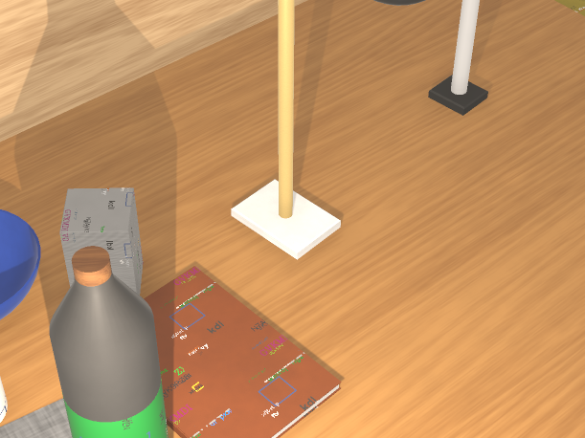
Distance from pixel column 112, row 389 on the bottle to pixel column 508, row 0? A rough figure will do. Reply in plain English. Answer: Close to 107 centimeters.
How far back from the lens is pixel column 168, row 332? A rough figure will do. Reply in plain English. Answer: That's 121 centimeters.
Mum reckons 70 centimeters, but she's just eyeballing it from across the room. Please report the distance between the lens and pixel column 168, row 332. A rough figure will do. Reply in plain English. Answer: 121 centimeters or so.
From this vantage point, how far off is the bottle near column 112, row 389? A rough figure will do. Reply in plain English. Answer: Approximately 92 centimeters.
